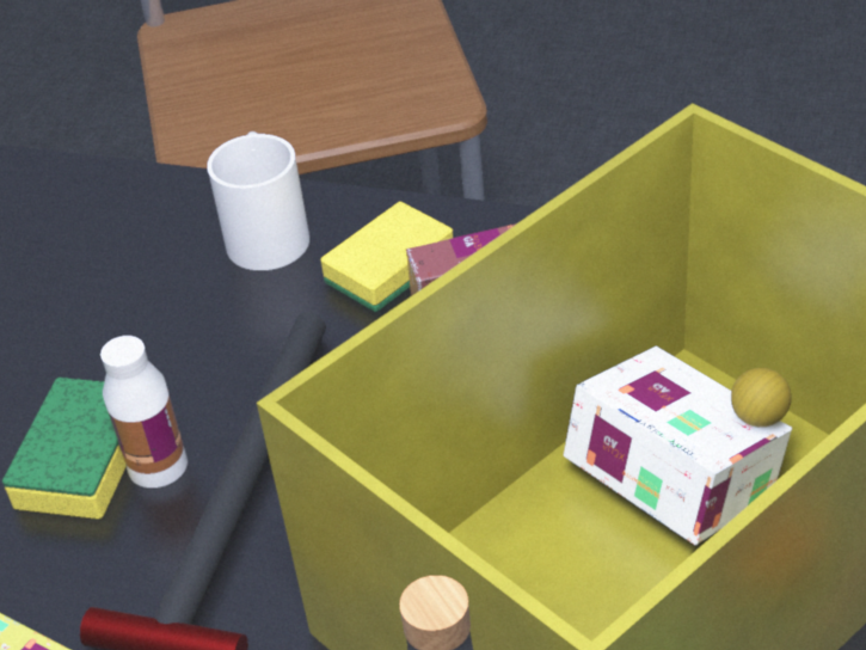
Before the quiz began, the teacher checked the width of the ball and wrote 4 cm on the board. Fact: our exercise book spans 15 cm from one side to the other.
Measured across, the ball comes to 4 cm.
